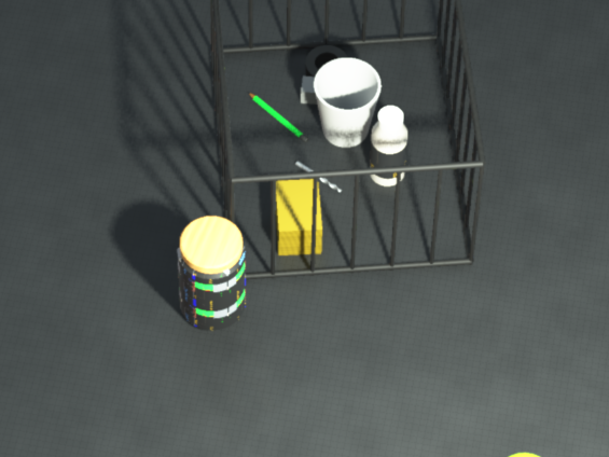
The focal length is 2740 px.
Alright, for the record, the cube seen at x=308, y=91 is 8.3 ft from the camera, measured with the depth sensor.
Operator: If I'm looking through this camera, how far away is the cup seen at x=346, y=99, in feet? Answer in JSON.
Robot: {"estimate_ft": 8.3}
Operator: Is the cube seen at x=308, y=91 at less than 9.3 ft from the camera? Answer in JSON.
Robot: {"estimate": true}
